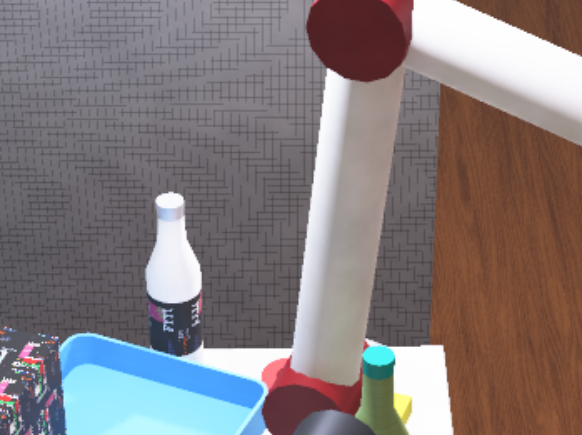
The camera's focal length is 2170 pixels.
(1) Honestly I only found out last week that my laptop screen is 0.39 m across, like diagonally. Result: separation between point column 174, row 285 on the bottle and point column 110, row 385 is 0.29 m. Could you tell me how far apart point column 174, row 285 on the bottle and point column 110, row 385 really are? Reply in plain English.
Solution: The direct distance between point column 174, row 285 on the bottle and point column 110, row 385 works out to 0.29 m.
